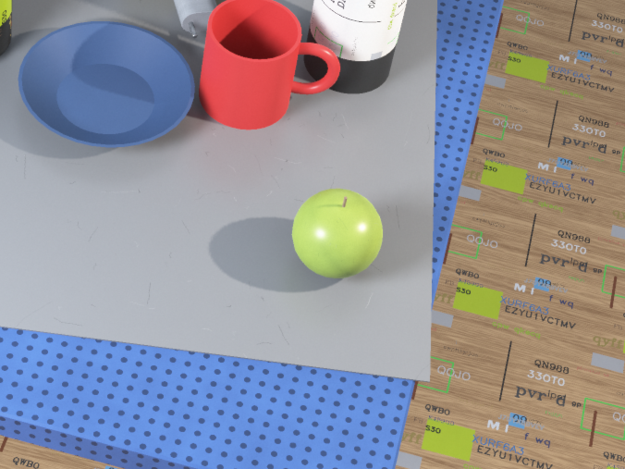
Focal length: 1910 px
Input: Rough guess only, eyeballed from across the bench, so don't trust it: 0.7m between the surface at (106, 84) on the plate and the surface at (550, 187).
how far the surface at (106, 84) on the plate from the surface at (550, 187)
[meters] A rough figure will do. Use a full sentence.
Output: From the surface at (106, 84) on the plate to the surface at (550, 187) it is 1.1m.
